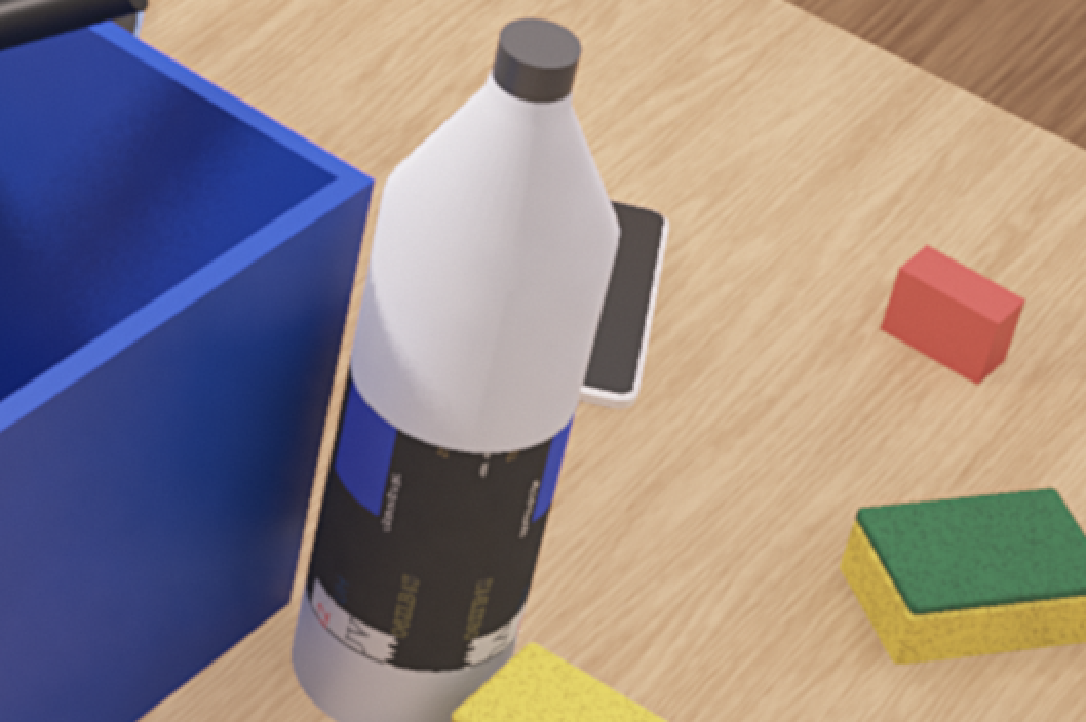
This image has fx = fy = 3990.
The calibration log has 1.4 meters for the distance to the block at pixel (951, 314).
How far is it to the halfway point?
0.7 meters
